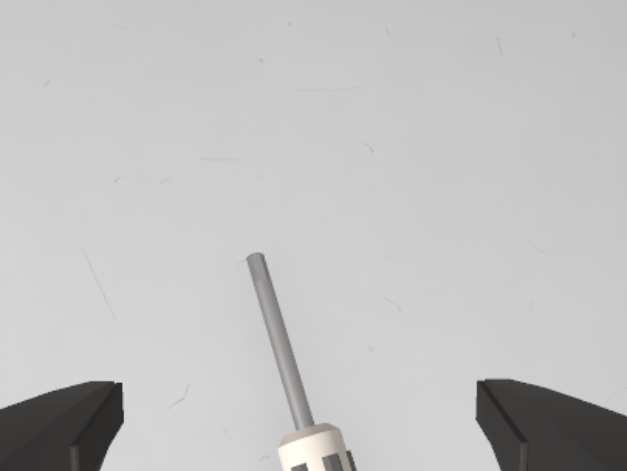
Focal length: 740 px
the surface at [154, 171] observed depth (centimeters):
27.3
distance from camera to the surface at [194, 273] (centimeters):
26
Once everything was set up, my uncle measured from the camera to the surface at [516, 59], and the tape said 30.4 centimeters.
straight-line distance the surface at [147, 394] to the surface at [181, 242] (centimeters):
5.5
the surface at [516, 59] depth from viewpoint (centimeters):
30.4
